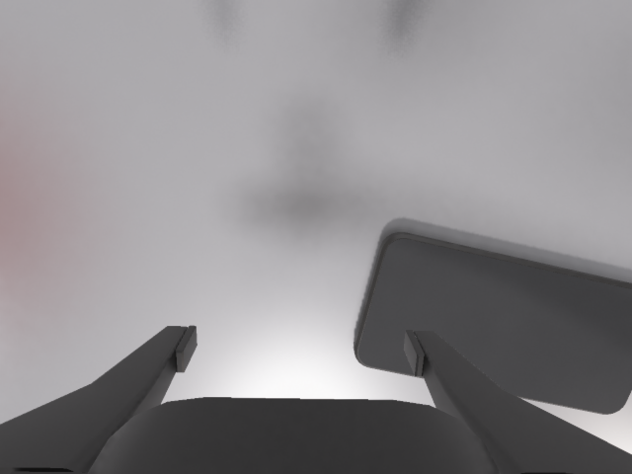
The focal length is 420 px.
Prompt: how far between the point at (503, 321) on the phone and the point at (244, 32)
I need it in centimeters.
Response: approximately 19.2 centimeters

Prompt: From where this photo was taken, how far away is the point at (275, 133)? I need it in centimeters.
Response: approximately 20.4 centimeters

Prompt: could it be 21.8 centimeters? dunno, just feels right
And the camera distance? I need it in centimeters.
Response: approximately 20.4 centimeters

